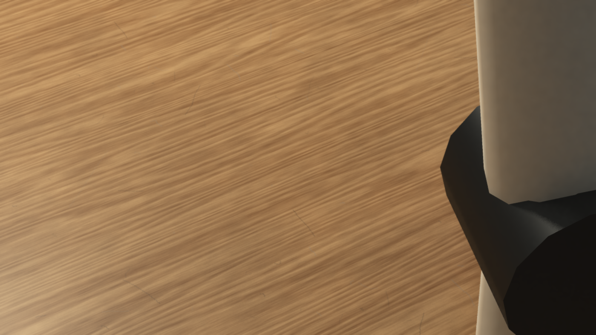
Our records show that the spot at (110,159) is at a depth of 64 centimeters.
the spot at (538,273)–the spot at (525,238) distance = 1 centimeter
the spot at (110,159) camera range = 64 centimeters
